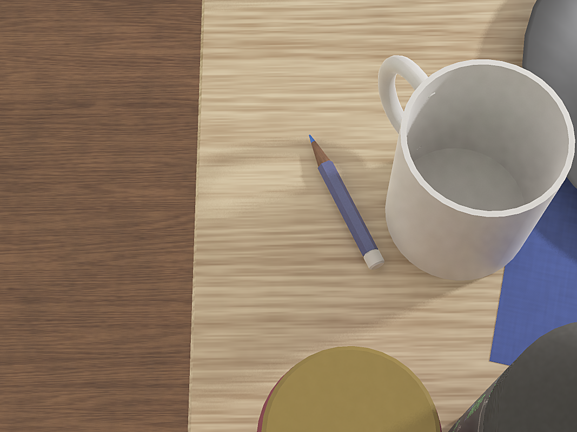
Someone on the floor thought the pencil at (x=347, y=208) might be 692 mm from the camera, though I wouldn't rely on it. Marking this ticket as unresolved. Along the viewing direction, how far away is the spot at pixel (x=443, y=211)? 462 mm
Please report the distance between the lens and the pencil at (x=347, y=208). 558 mm
